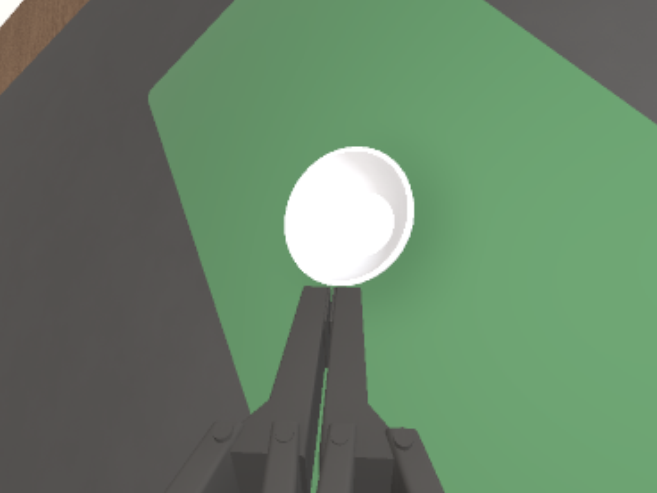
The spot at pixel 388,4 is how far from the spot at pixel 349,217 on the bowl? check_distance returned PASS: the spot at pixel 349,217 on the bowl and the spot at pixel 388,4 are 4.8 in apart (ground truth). 4.8 in
